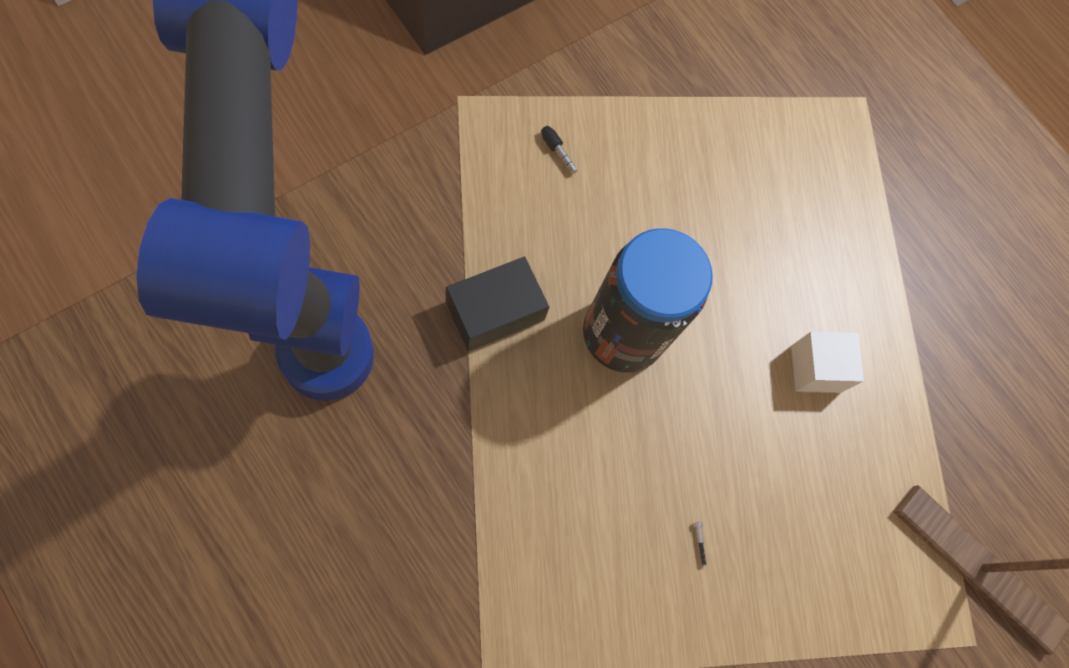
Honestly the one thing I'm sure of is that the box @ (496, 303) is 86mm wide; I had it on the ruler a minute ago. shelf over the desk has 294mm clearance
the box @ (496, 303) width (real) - 86mm
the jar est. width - 78mm
